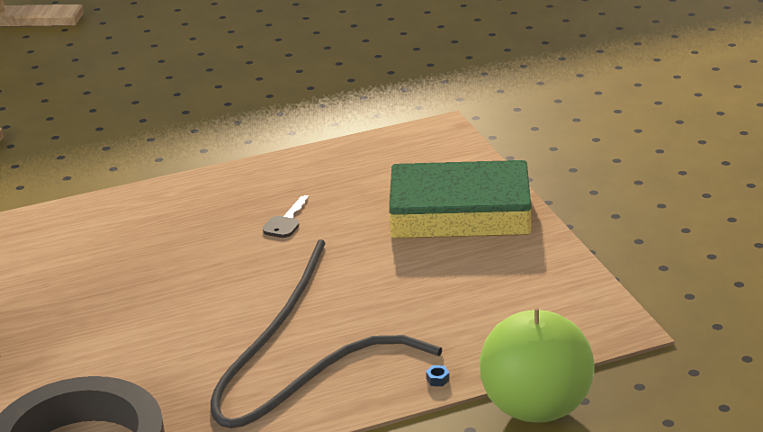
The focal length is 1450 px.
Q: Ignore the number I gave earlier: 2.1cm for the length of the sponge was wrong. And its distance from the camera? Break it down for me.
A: Actual span ≈ 10.1 cm
Endpoints: (389, 200), (530, 197)
Span in the image = √((530 - 389)² + (200 - 197)²) = 141 px
Depth = focal length × actual span / span in the image = 1450 × 10.1 / 141 = 103.9 cm
